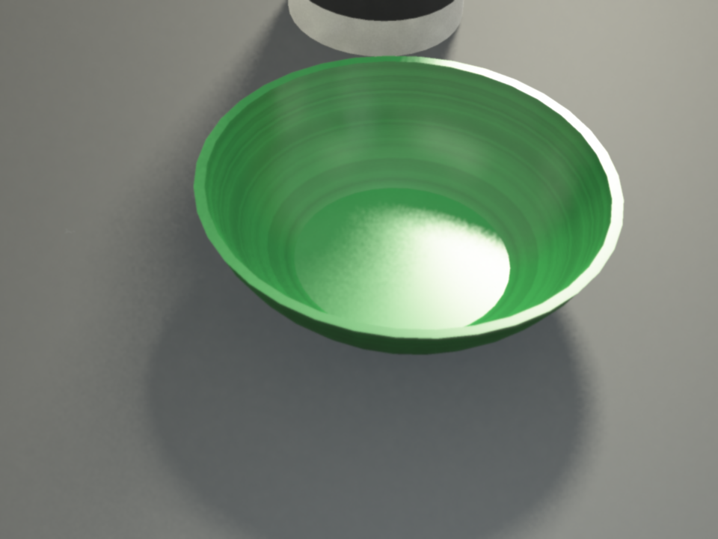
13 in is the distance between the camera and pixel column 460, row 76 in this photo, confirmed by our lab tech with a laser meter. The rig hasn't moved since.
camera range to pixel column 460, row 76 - 13 in.
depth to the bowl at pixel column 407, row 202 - 13 in.
